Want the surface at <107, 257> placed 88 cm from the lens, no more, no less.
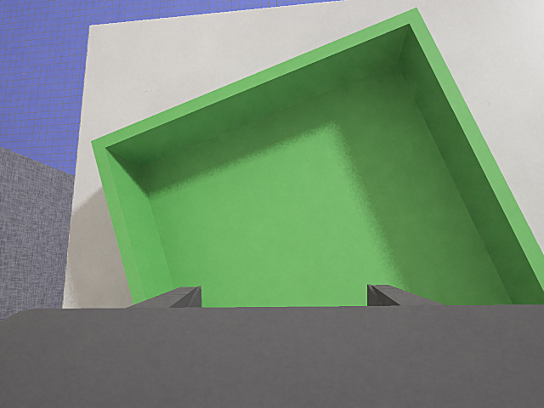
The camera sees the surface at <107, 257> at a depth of 27 cm.
